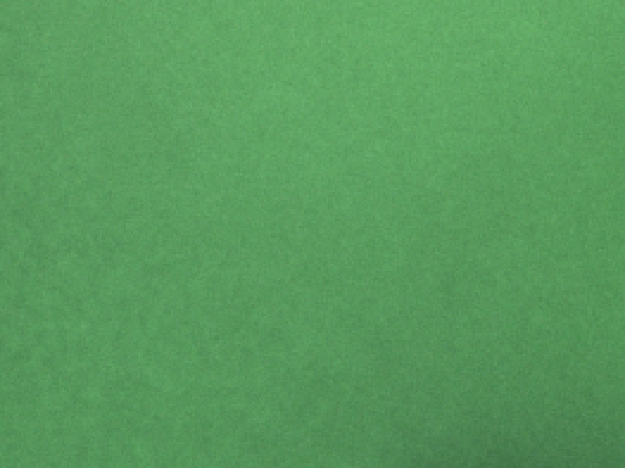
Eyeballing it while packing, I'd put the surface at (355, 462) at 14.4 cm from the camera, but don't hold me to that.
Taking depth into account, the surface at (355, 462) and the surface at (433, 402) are 1.6 cm apart.
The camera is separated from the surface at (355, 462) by 11.1 cm.
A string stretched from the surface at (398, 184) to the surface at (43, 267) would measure 5.4 cm.
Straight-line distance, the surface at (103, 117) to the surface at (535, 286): 6.9 cm.
